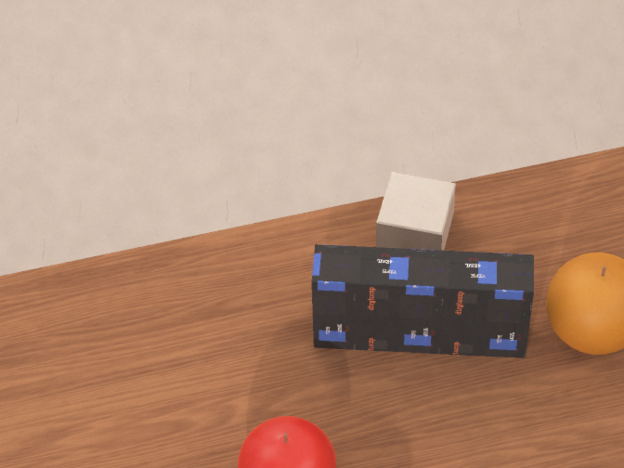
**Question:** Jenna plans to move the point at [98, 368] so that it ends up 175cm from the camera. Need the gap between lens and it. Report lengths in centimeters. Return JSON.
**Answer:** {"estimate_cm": 138}

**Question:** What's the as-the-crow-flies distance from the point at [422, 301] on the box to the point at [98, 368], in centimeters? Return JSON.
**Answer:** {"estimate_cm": 26}

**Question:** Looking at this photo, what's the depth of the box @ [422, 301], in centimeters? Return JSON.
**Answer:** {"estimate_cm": 132}

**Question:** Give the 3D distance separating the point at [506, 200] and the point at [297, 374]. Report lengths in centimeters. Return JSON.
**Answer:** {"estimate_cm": 25}

